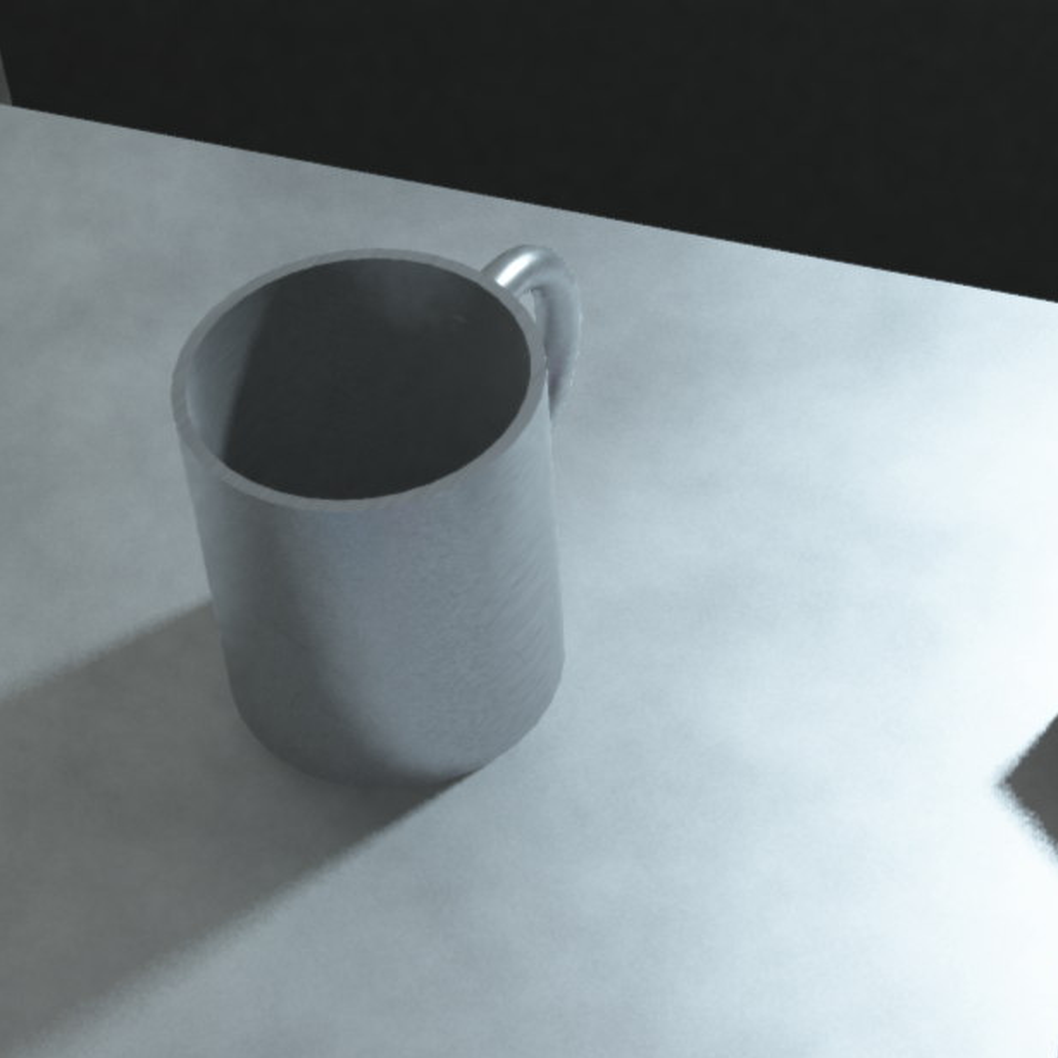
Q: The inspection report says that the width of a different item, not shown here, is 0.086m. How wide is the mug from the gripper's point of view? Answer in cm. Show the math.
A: Distance ≈ 54.4 cm
Endpoints: (195, 516), (555, 516)
Size in pixels = 555 − 195 = 360 px
Focal length ≈ 2720 px
Real size = distance × size in pixels / focal length = 54.4 × 360 / 2720 = 7.2 cm
